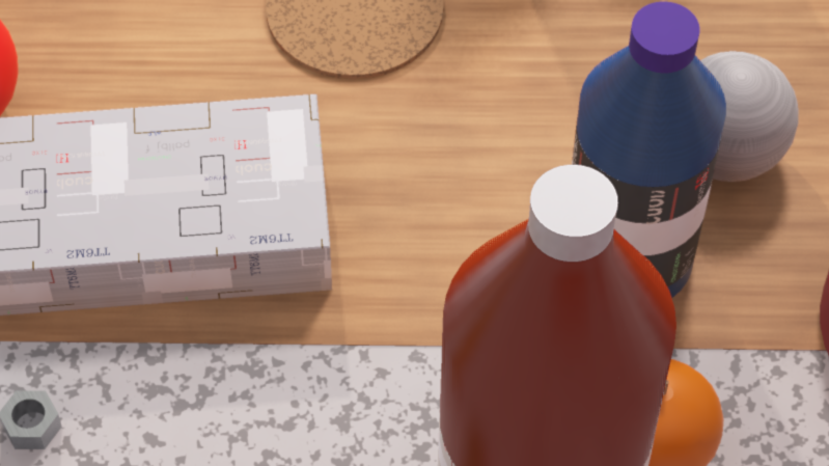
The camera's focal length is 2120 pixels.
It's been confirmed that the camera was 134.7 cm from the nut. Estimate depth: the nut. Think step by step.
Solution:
Depth ≈ 134.7 cm (from the question)
Answer: 134.7 cm
